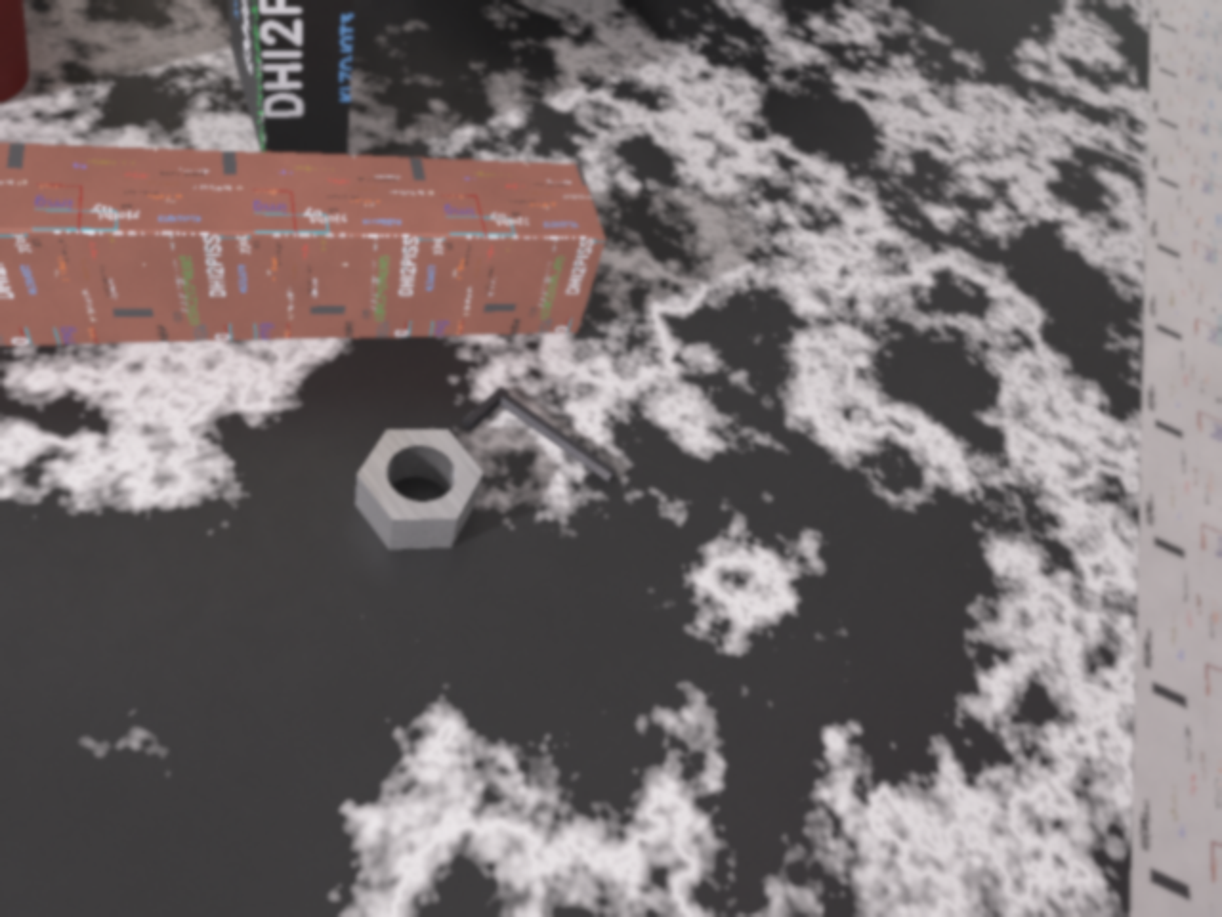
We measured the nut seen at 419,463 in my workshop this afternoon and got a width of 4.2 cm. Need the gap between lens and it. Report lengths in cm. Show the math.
Actual size = 4.2 cm (from the question)
Edge pixels: (358, 489), (478, 489)
Size in pixels = 478 - 358 = 120 px
Focal length ≈ 980 px
Distance = focal length × actual size / size in pixels = 980 × 4.2 / 120 = 34.3 cm
